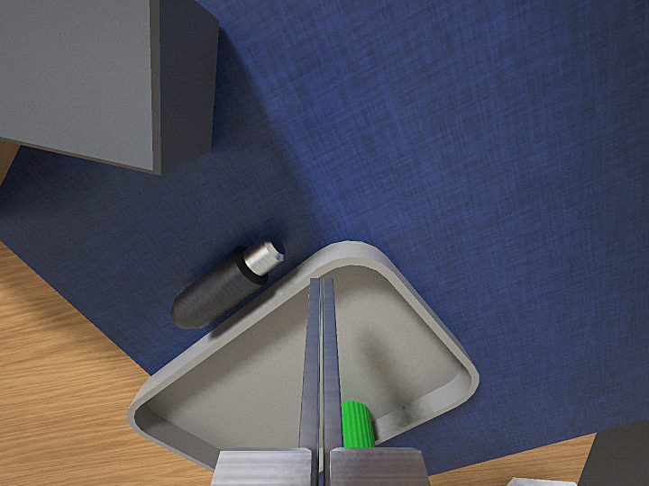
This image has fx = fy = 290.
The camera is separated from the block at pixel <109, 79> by 59 mm.
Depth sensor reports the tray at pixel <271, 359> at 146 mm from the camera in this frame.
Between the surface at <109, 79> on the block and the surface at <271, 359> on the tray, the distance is 129 mm.
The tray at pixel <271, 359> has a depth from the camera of 146 mm.
